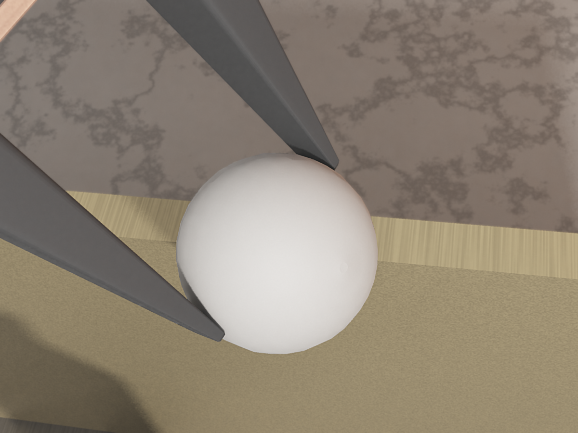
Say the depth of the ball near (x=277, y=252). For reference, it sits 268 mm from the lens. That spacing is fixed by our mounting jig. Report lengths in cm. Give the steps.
Depth ≈ 26.8 cm (given)
So the depth is 26.8 cm.
